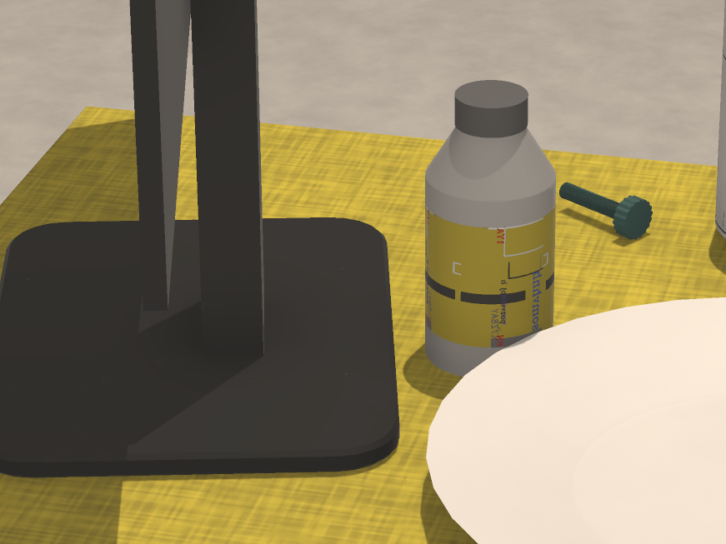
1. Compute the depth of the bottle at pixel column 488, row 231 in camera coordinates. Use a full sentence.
The bottle at pixel column 488, row 231 sits 1.253 m from the camera.
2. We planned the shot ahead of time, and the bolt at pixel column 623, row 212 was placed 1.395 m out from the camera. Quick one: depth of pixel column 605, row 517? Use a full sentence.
The range from the camera to pixel column 605, row 517 is 1.173 m.
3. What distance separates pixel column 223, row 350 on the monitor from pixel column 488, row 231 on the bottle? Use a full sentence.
As the crow flies, pixel column 223, row 350 on the monitor to pixel column 488, row 231 on the bottle is 0.122 m.
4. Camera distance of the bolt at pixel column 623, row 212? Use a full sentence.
The bolt at pixel column 623, row 212 has a depth from the camera of 1.395 m.
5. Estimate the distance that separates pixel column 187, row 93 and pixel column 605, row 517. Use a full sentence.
The vector from pixel column 187, row 93 to pixel column 605, row 517 has a length of 2.543 m.
